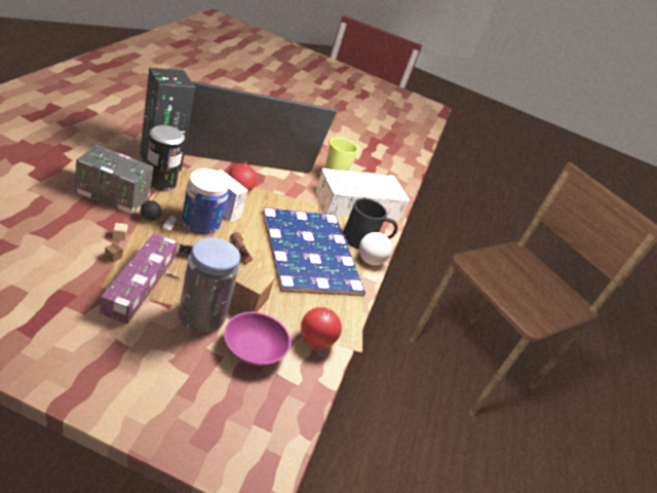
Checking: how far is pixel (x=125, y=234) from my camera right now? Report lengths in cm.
102
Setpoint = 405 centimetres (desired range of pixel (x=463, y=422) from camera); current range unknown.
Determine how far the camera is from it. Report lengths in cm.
211
